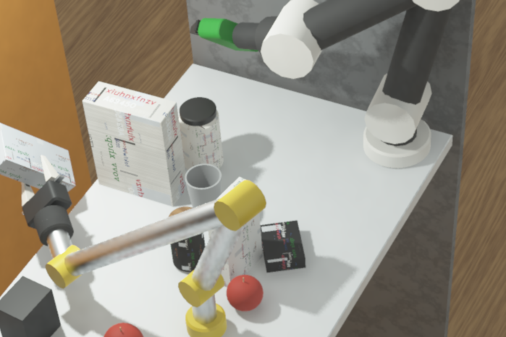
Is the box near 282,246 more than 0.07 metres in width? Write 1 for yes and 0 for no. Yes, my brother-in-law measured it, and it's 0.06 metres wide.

0

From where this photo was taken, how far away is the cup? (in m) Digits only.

2.04

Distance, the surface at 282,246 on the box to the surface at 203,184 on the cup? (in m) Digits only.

0.17

